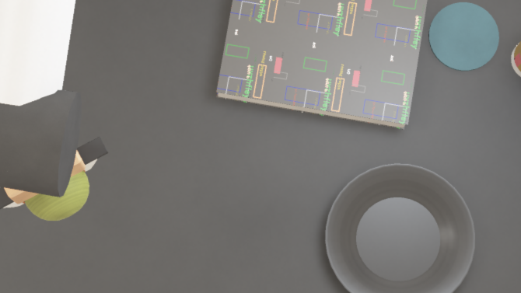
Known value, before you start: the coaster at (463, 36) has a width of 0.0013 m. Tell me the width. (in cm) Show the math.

0.0013 m can't be right, so I'll go by the picture.
Distance from the camera ≈ 153.0 cm
Edges: (428, 36), (498, 36)
Apparent size = 498 − 428 = 70 px
Focal length ≈ 1230 px
Real size = distance from the camera × apparent size ÷ focal length = 153.0 × 70 ÷ 1230 = 8.7 cm
